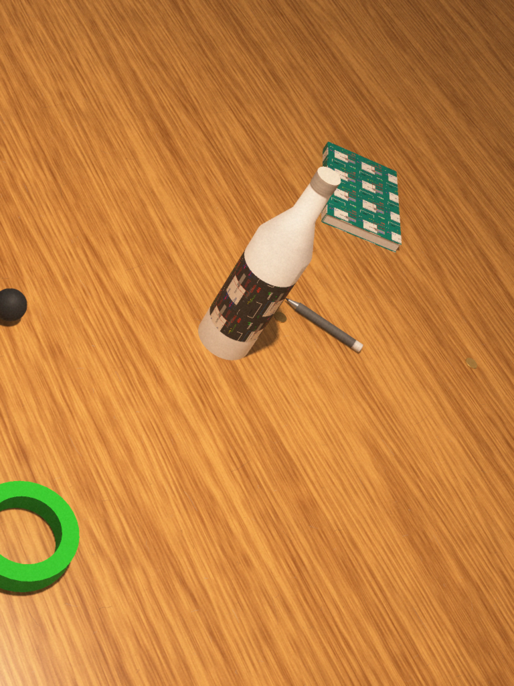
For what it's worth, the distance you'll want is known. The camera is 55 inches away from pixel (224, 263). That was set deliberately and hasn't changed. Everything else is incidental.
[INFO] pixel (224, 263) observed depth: 55 inches
